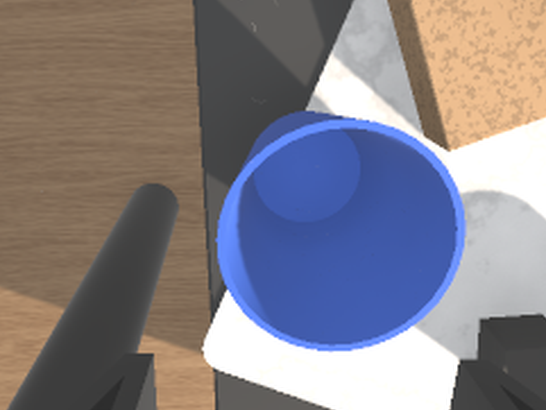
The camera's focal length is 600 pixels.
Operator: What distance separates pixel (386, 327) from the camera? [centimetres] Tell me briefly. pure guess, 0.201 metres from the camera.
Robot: 23.2 centimetres, roughly.
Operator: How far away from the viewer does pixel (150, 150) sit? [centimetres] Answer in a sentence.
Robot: I'd say 104.4 centimetres.
